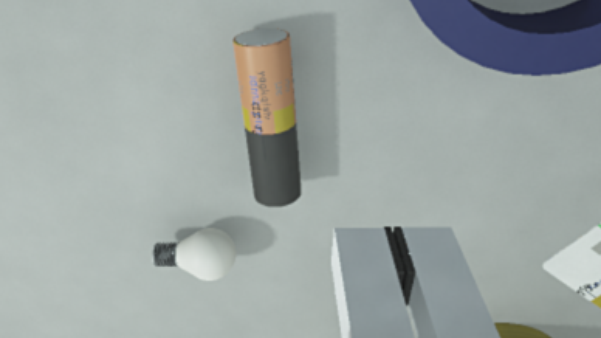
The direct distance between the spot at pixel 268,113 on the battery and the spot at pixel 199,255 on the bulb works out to 79mm.
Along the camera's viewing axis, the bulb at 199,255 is 228mm out.
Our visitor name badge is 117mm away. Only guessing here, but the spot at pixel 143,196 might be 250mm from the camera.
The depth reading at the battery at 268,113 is 189mm.
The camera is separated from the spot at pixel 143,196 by 238mm.
